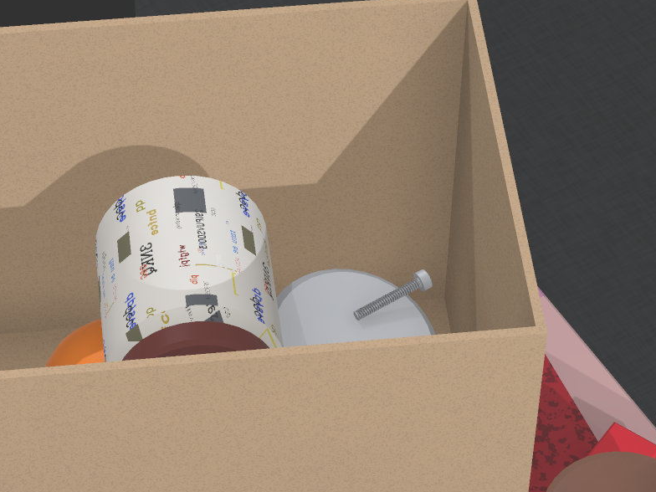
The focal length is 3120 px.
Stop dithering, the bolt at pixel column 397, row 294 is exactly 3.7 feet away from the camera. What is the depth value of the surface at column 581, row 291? 6.8 feet
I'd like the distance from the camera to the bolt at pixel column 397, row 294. 3.7 feet
